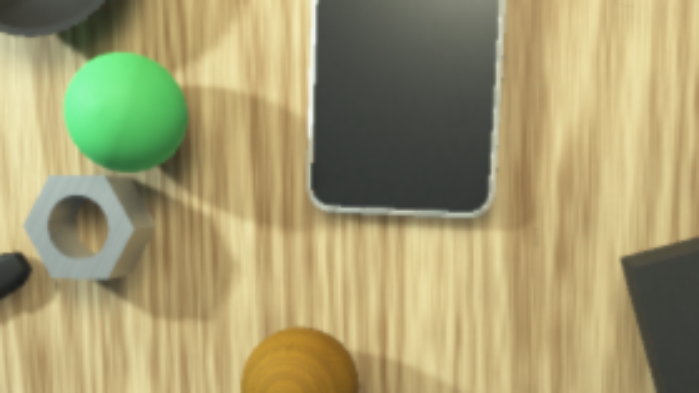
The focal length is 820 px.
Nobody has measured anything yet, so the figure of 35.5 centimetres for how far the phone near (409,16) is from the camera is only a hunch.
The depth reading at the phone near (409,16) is 29.9 centimetres.
